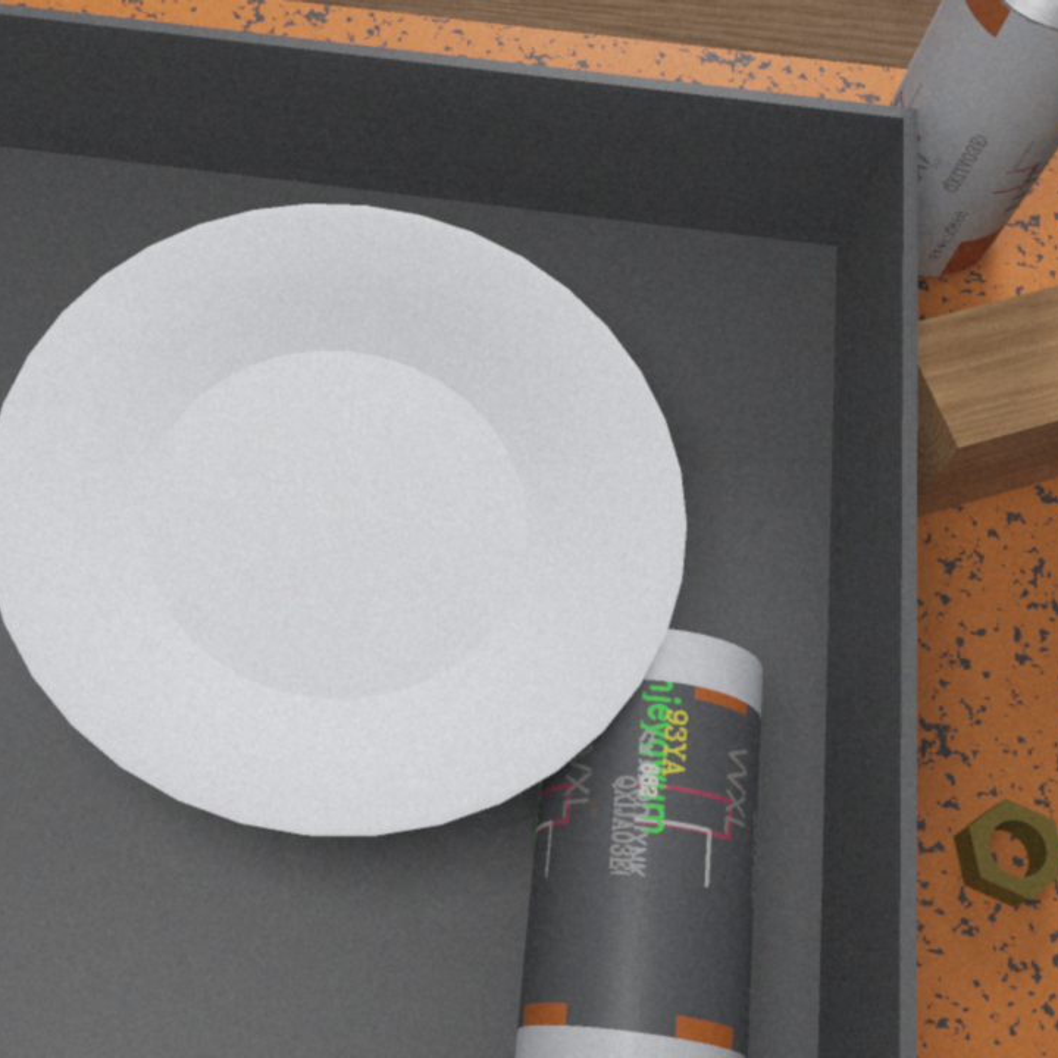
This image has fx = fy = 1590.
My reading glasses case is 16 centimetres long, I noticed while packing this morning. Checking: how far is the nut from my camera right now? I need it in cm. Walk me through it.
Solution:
True size ≈ 3.3 cm
Endpoints: (967, 885), (1054, 820)
Apparent size = √((1054 - 967)² + (885 - 820)²) = 109 px
Depth = focal length × true size / apparent size = 1590 × 3.3 / 109 = 48.1 cm
